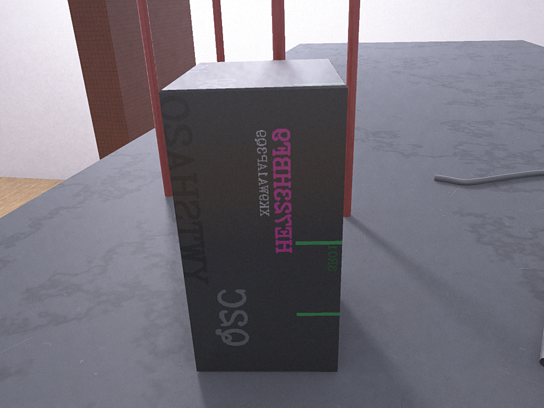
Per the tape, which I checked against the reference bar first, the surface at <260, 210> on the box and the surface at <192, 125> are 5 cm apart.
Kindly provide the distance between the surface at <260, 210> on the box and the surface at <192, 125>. Measured in 3D, the distance from the surface at <260, 210> on the box to the surface at <192, 125> is 5 cm.
